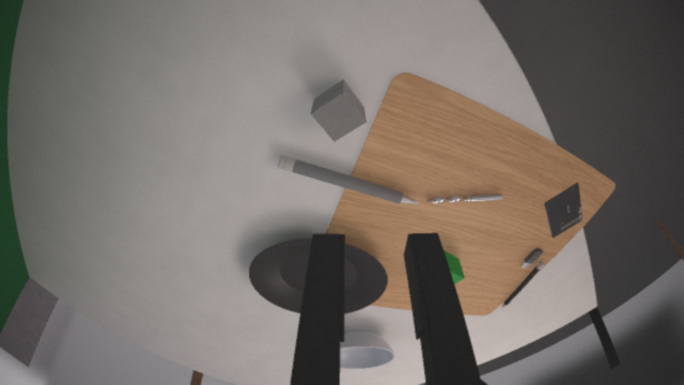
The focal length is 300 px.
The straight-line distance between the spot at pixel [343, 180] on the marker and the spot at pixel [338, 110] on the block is 8 cm.
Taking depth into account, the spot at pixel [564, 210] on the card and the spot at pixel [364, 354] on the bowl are 45 cm apart.
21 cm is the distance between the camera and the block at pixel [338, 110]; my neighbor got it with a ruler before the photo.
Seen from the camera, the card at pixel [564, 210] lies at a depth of 31 cm.
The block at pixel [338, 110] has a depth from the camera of 21 cm.
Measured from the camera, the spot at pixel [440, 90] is 23 cm away.
